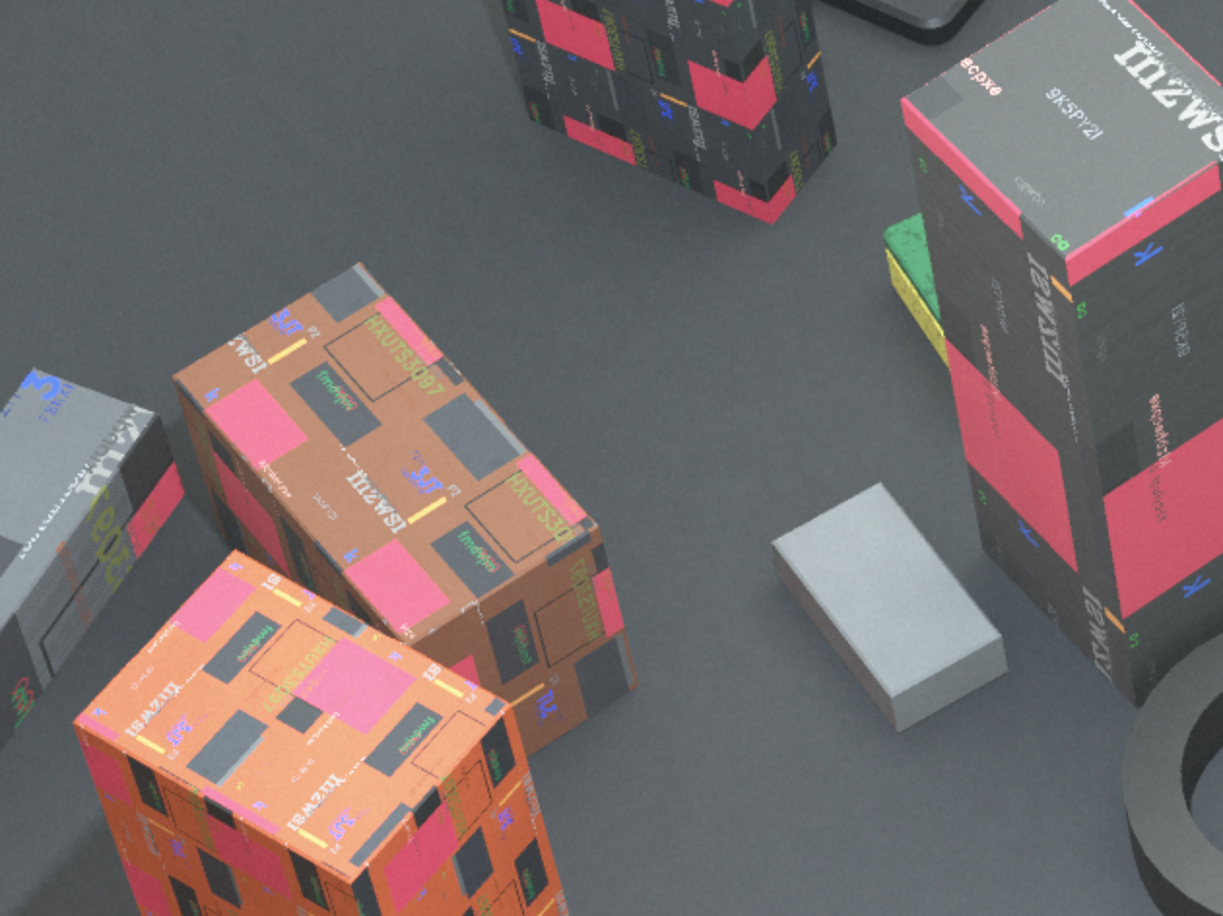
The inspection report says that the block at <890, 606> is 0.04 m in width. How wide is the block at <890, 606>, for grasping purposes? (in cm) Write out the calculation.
Physical span ≈ 4.0 cm (as stated)
So the width is 4.0 cm.
